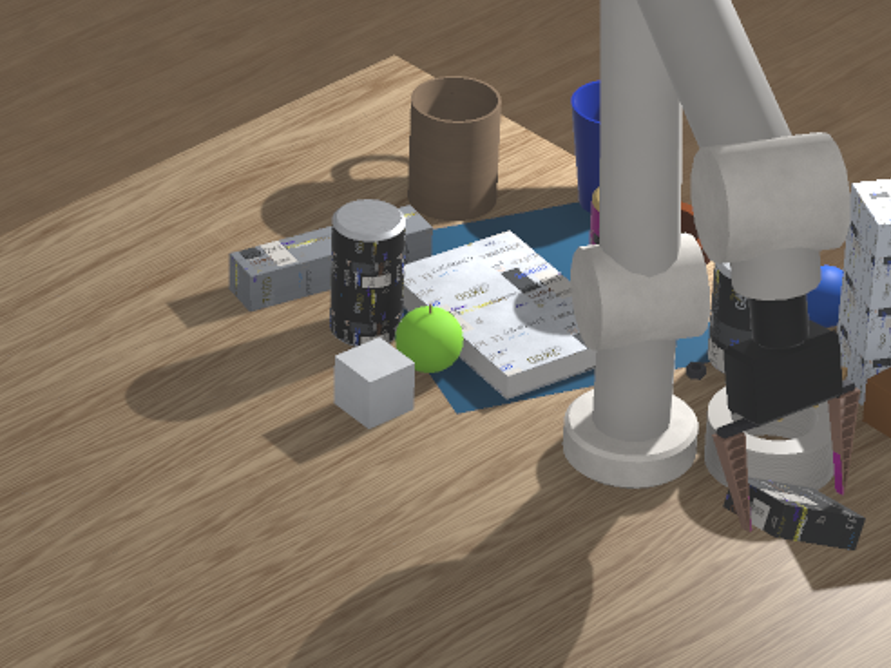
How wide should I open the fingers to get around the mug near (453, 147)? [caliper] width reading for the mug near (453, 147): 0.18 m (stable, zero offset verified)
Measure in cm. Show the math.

True span = 18.0 cm (given)
Answer: 18.0 cm
